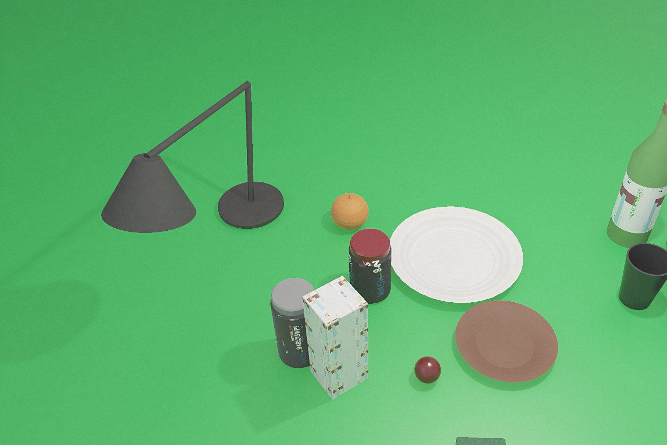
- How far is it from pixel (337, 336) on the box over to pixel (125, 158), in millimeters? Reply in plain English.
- My estimate is 817 mm.
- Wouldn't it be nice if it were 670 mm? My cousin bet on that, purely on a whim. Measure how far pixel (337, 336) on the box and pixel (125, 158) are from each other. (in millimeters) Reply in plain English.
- About 817 mm.
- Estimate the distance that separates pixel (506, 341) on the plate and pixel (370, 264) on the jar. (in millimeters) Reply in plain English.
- Close to 262 mm.
